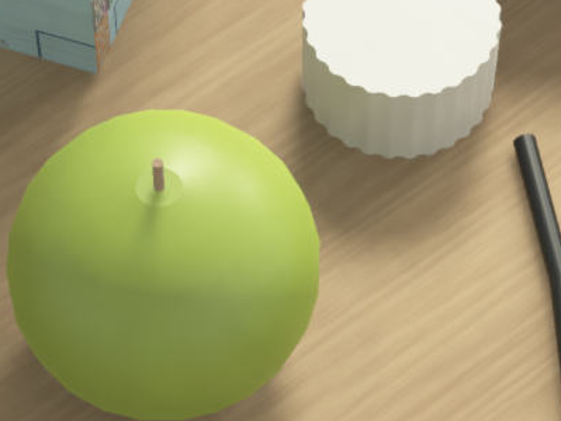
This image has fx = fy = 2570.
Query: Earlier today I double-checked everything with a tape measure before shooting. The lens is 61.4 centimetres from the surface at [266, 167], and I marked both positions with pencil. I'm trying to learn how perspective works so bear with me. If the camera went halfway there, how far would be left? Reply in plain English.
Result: That comes to 30.7 centimetres.
